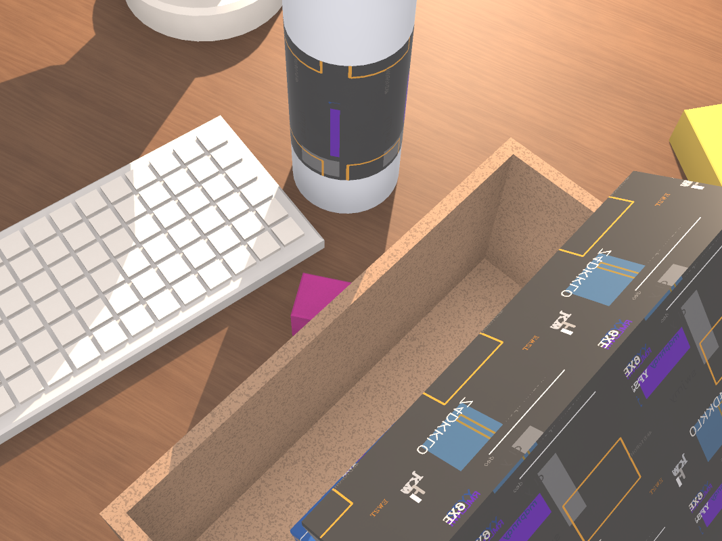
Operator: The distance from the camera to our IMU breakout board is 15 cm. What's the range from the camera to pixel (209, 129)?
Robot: 66.6 cm.
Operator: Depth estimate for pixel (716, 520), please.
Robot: 41.4 cm.
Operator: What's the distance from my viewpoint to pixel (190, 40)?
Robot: 72.4 cm.
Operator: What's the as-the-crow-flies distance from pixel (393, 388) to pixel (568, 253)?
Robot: 21.4 cm.
